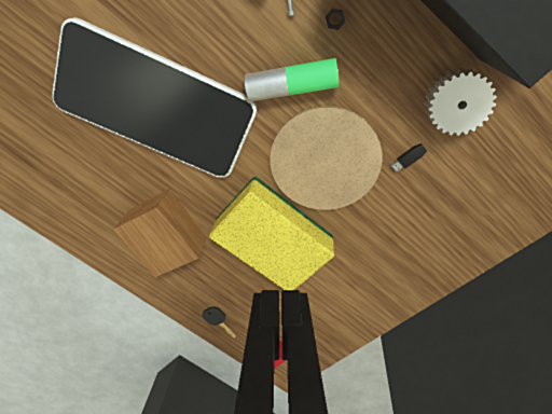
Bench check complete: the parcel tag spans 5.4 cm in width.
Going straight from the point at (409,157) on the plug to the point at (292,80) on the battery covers 12 cm.
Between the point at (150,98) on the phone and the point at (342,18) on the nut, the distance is 16 cm.
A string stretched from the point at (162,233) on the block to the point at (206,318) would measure 14 cm.
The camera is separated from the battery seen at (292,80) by 30 cm.
